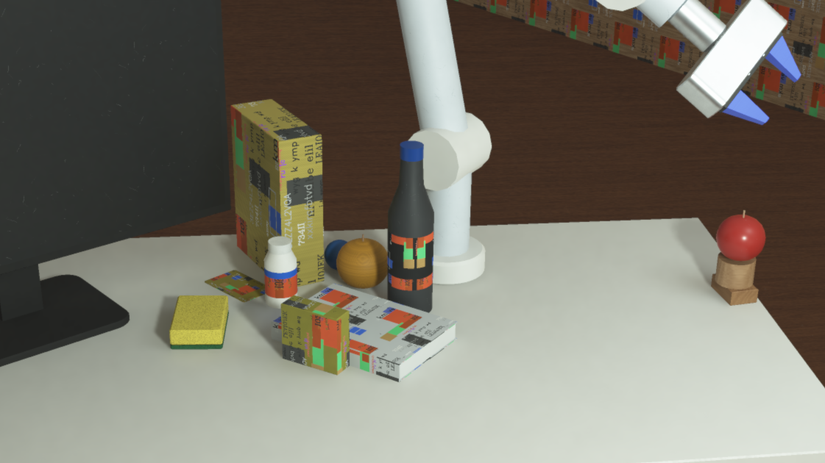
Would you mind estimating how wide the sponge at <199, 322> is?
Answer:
0.07 m
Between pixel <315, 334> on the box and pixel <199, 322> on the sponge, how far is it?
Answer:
0.17 m
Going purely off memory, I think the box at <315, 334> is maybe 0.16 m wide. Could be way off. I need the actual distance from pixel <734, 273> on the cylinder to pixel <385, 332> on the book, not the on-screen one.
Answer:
0.49 m
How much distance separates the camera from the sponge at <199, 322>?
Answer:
1.77 m
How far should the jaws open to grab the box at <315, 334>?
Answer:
0.09 m
